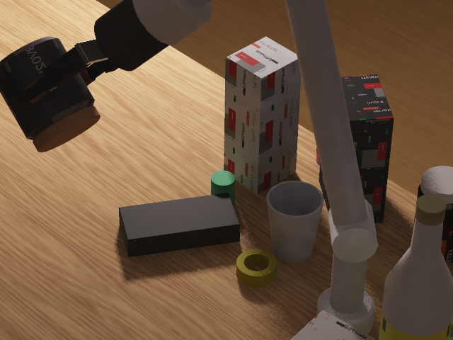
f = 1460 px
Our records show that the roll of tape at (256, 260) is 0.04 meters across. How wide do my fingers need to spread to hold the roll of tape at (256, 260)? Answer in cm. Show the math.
Real span ≈ 4.0 cm, as given
So the width is 4.0 cm.
